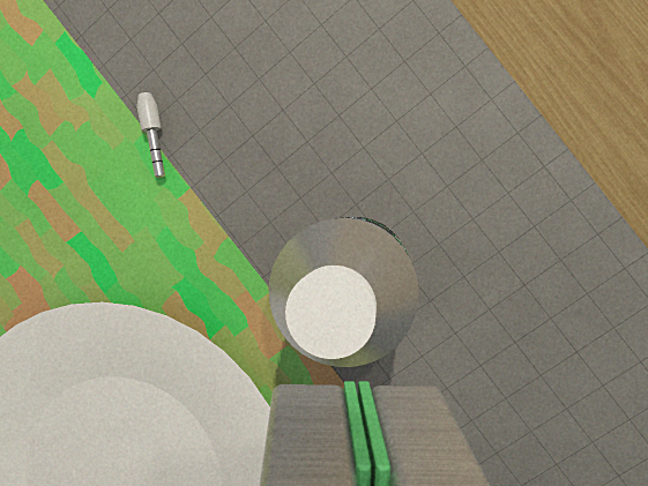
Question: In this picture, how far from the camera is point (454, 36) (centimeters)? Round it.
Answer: 29 cm

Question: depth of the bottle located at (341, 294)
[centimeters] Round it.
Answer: 16 cm

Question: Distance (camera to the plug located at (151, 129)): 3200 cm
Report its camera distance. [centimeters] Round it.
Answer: I think there's been a mix-up: it looks like 30 cm, not 3200 cm.

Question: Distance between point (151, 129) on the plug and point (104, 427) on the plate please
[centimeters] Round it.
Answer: 20 cm

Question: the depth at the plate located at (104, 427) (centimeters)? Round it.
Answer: 32 cm

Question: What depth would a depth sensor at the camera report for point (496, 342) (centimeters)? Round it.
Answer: 29 cm

